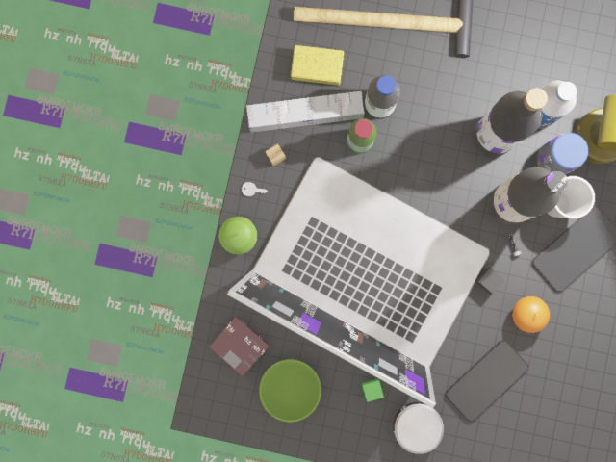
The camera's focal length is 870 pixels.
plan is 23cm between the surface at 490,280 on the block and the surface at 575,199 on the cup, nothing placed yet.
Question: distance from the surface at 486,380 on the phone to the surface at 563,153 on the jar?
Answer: 41cm.

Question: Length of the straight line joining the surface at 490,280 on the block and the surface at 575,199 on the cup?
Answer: 21cm.

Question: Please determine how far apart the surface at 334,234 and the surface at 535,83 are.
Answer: 46cm.

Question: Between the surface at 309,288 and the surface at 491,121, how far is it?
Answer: 42cm.

